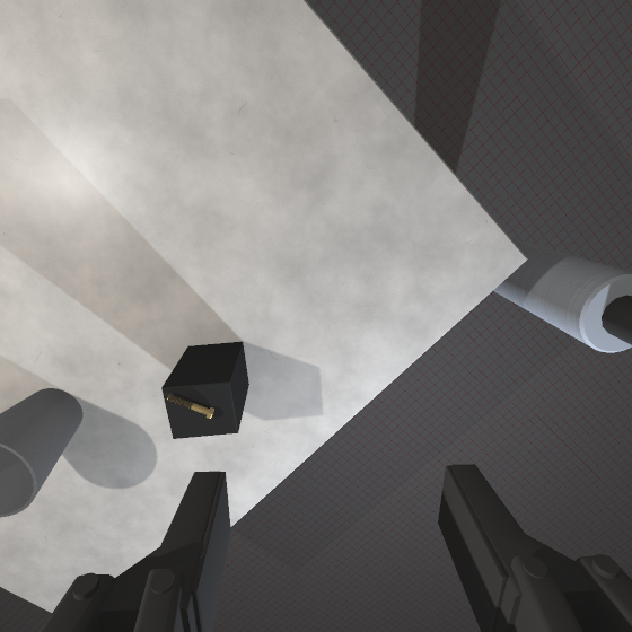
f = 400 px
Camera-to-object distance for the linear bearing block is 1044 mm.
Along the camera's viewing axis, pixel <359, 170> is 391 mm out.
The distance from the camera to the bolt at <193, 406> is 352 mm.
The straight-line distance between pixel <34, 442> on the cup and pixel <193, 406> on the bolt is 158 mm.
